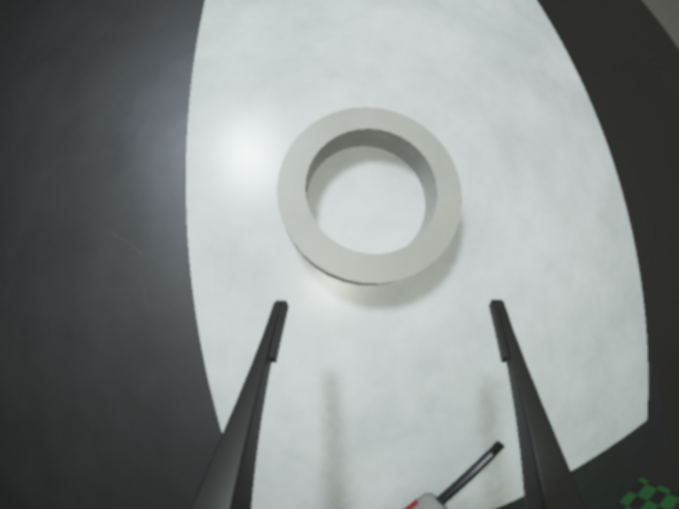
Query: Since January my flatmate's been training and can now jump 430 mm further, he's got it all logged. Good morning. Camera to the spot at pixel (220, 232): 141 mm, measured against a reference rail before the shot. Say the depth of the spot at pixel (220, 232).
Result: 141 mm
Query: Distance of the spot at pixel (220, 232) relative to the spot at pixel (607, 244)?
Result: 217 mm
